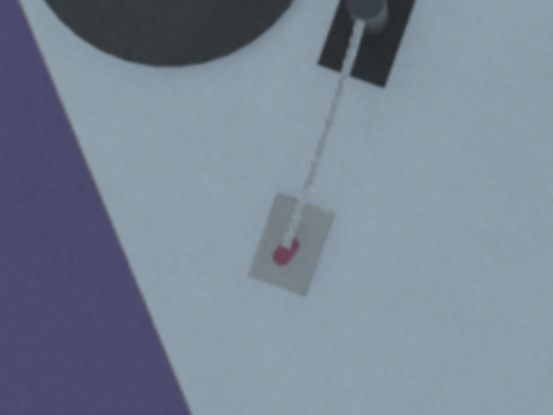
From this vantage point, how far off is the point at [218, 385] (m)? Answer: Maybe 2.43 meters.
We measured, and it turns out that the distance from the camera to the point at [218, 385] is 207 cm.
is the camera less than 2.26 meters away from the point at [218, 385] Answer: yes
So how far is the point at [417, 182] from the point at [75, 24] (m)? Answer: It comes to 0.28 meters.
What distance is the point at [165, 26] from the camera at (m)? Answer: That's 2.05 meters.
